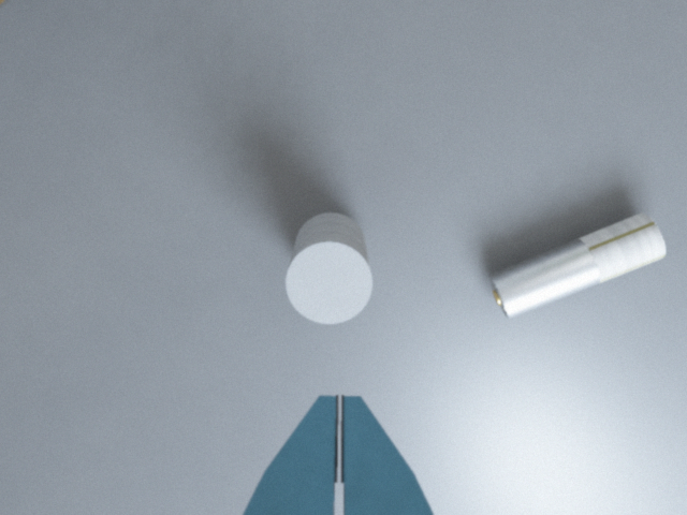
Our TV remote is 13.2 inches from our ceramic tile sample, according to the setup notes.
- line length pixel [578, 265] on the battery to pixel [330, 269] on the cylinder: 4.2 inches
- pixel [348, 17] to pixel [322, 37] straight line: 0.5 inches
